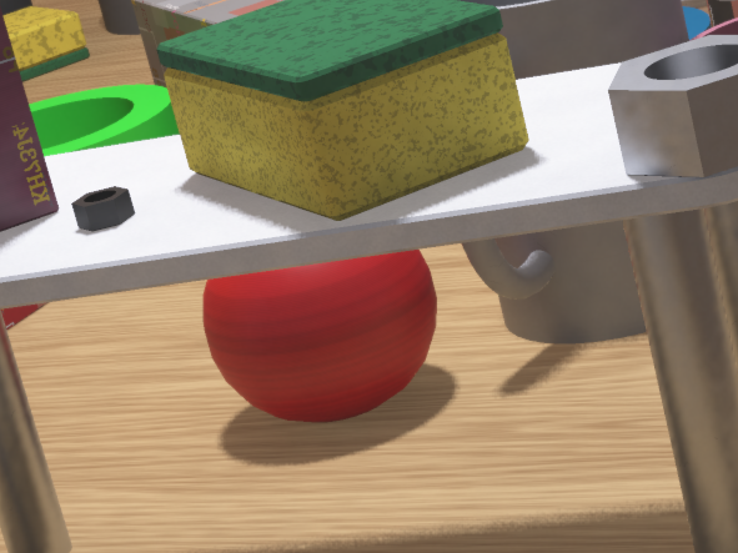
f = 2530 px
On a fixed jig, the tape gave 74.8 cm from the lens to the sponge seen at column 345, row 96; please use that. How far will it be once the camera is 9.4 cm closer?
65.4 cm
